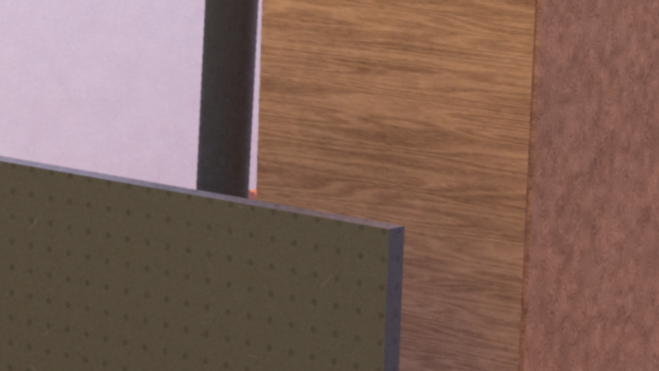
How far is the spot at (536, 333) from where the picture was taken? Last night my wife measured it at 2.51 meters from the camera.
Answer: 2.51 meters.
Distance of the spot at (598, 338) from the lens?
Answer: 2.6 meters.
